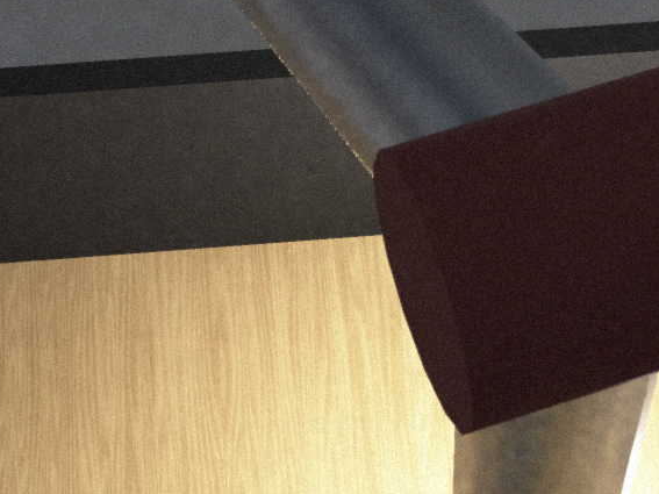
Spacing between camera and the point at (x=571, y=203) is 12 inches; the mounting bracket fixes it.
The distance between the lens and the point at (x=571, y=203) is 12 inches.
